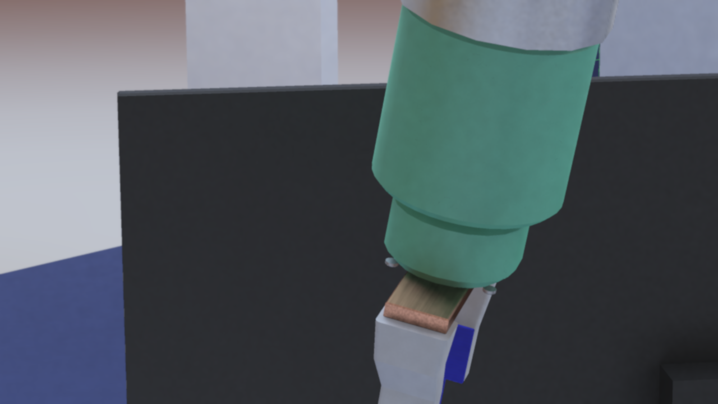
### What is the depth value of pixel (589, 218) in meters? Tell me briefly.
1.102 meters, roughly.

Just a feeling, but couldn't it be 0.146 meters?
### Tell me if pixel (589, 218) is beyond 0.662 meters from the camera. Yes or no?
yes

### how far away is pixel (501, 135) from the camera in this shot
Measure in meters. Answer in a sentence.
Its depth is about 0.865 meters.

